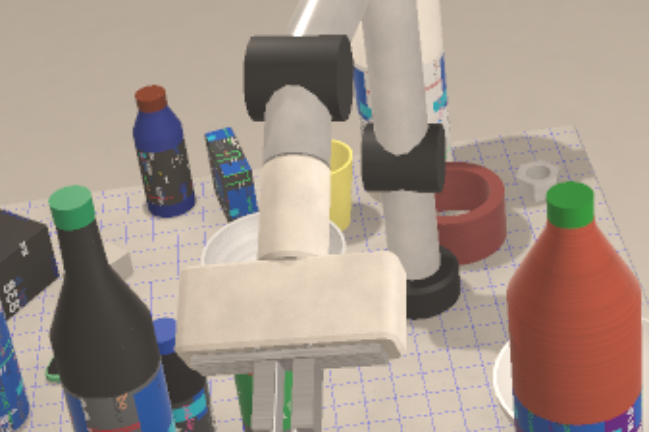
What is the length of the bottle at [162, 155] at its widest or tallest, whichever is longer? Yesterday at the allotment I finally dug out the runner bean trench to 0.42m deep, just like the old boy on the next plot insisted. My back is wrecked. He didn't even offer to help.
The overall length of the bottle at [162, 155] works out to 0.14m.
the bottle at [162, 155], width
Width-wise, the bottle at [162, 155] comes in at 0.05m.
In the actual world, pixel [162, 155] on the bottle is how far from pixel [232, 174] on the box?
The Euclidean distance from pixel [162, 155] on the bottle to pixel [232, 174] on the box measures 0.08m.
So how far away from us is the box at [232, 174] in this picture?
The box at [232, 174] has a depth from the camera of 1.52m.
